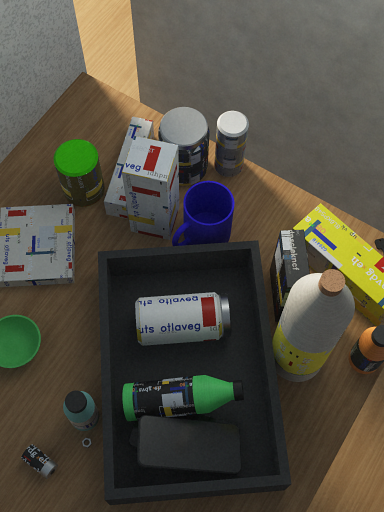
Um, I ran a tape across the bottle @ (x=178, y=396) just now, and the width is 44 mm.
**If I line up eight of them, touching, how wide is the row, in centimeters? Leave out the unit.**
35.2

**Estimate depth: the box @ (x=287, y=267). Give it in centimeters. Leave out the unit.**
81.7

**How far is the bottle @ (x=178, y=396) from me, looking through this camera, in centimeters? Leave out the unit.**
81

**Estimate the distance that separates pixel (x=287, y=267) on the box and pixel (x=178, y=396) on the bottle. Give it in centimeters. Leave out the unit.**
19.8

